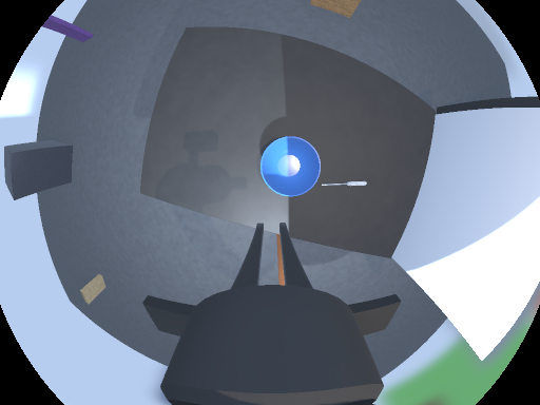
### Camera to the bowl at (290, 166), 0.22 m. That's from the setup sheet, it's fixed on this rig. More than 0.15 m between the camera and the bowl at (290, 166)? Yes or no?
yes

